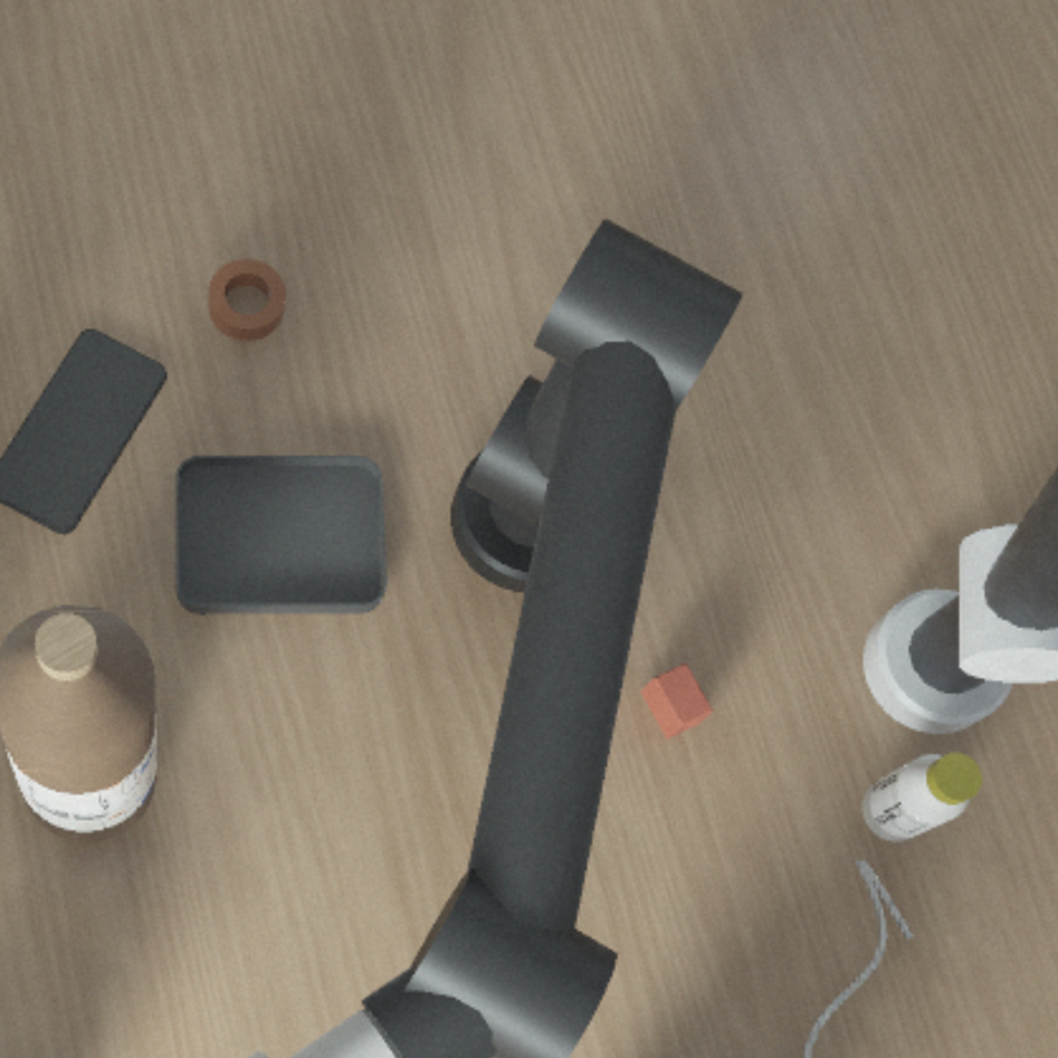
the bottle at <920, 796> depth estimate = 45.8 in
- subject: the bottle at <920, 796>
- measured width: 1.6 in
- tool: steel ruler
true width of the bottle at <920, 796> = 1.6 in
